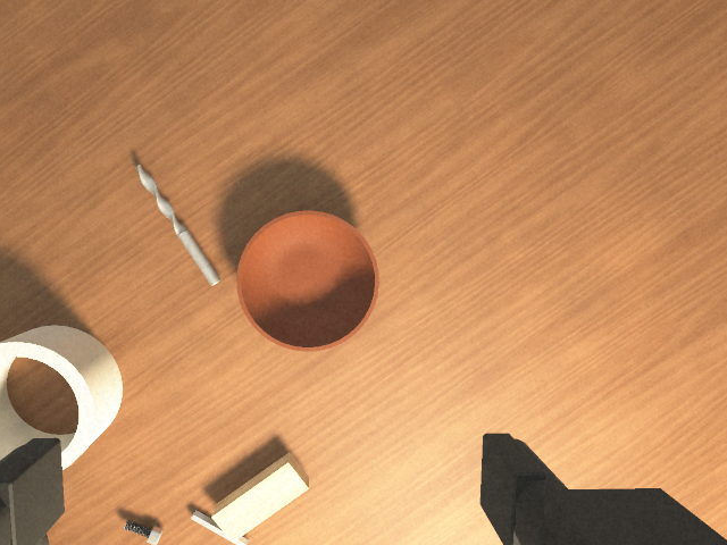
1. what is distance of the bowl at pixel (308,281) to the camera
14.2 inches
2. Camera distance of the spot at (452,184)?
14.4 inches
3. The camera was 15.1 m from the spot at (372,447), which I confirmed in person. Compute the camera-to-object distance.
Roughly 15.1 inches. The 15.1 m figure must have the wrong number or unit.
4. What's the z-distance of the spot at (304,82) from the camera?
13.6 inches
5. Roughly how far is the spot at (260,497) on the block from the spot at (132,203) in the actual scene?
9.5 inches
